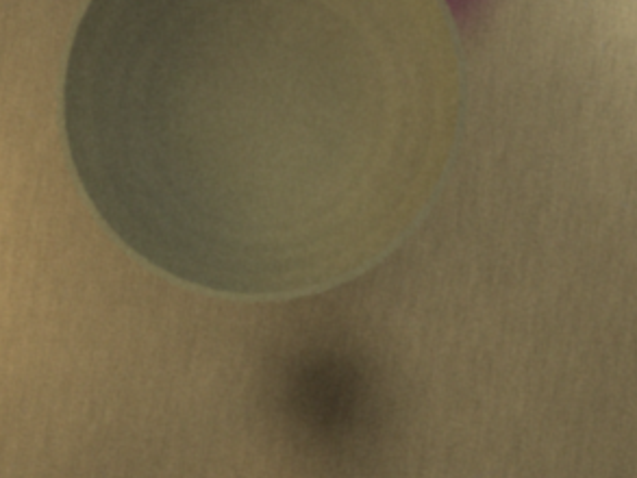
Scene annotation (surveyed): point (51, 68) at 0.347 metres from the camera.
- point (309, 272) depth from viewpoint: 0.317 metres.
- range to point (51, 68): 0.347 metres.
